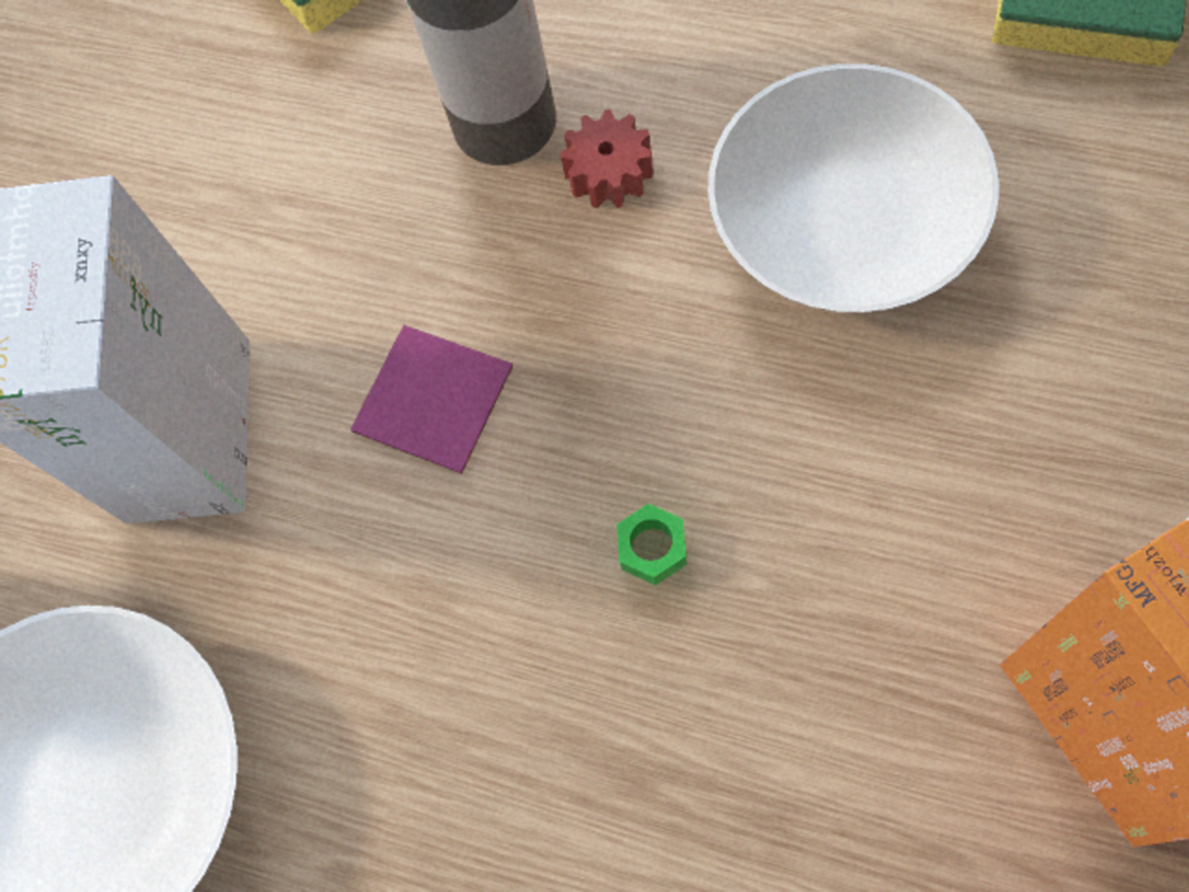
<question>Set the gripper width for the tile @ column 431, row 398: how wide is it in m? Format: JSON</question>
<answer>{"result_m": 0.064}</answer>
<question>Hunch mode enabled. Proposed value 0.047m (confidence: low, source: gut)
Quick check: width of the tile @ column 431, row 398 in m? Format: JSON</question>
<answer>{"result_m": 0.064}</answer>
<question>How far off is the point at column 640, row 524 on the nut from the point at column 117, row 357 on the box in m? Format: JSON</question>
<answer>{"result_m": 0.248}</answer>
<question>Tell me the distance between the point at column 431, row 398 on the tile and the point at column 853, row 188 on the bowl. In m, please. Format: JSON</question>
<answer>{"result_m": 0.25}</answer>
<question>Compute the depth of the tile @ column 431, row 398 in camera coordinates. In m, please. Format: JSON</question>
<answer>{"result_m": 0.651}</answer>
